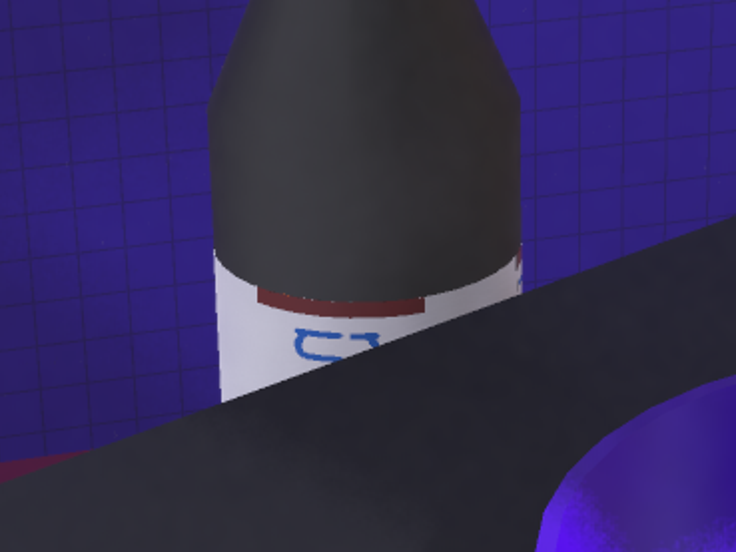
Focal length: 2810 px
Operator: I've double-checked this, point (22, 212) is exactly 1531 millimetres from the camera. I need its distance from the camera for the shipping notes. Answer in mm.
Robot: That's 1531 millimetres.
